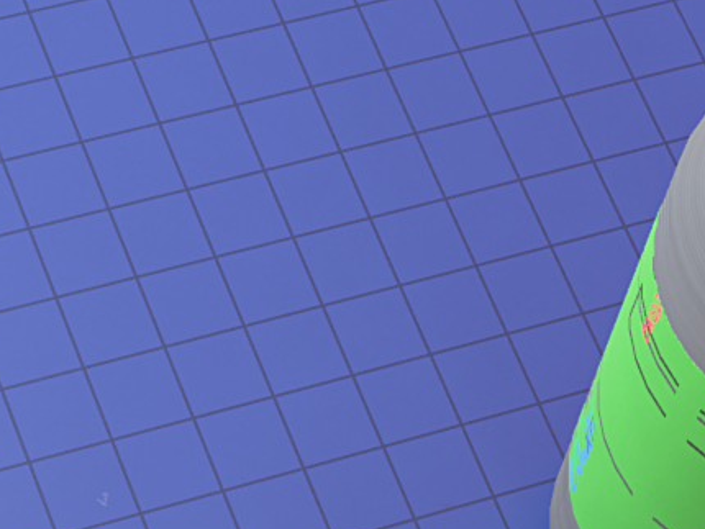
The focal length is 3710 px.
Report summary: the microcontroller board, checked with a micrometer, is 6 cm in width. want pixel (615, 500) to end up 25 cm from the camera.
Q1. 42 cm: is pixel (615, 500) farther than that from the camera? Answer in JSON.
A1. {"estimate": true}

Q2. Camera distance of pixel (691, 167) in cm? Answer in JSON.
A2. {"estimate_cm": 47}

